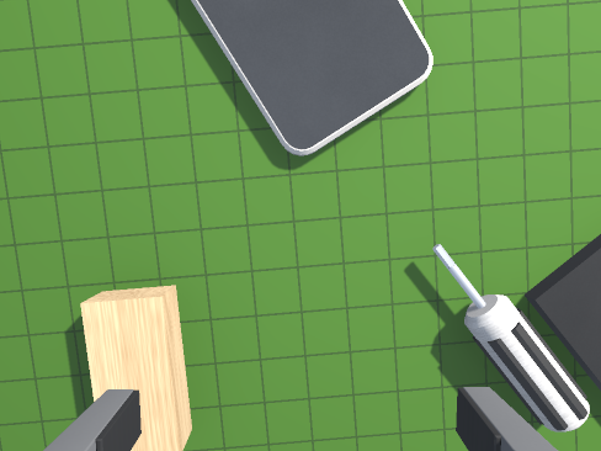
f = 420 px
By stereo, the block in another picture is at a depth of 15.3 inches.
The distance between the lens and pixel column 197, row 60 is 6.7 inches.
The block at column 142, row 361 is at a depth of 6.4 inches.
